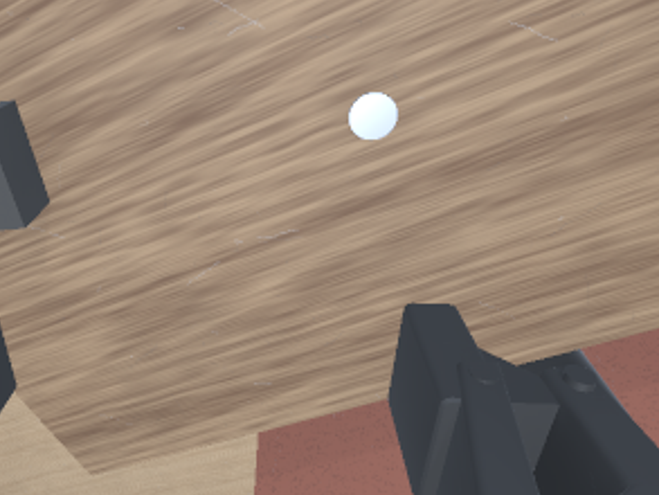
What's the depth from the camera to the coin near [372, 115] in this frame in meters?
approx. 0.246 meters
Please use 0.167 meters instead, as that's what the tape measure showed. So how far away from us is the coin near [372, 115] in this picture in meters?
0.167 meters
